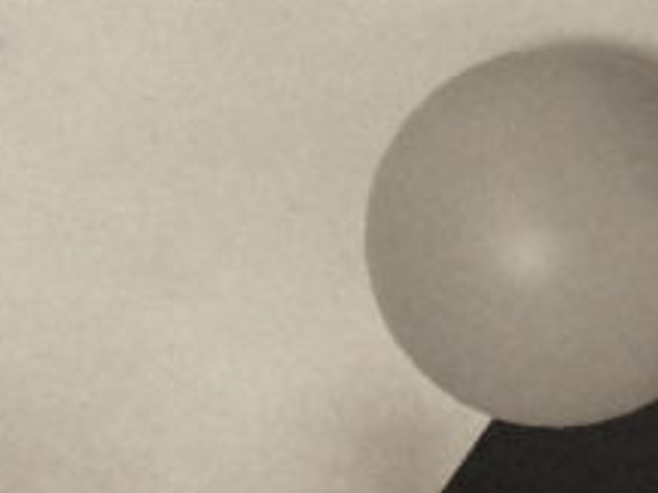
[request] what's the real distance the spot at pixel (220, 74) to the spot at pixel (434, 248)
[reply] 45 mm
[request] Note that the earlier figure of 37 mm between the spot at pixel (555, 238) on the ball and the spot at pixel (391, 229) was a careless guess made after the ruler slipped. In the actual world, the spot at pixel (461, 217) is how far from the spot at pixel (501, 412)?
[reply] 24 mm
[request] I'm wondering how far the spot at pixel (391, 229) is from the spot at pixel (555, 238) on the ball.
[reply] 19 mm
